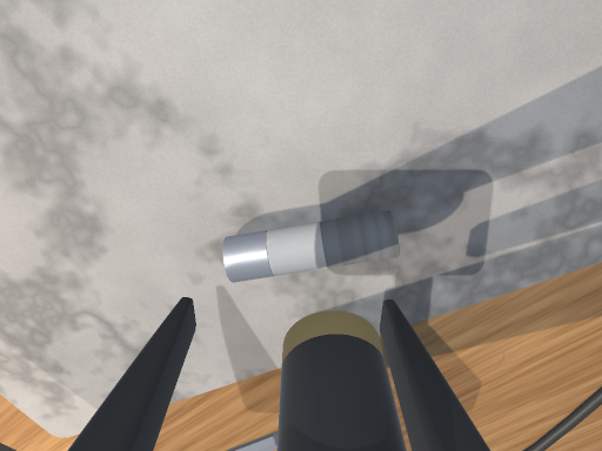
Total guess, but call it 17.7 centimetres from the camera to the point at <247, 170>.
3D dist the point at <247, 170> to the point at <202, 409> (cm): 14.2
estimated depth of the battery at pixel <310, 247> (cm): 14.3
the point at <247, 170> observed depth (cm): 14.7
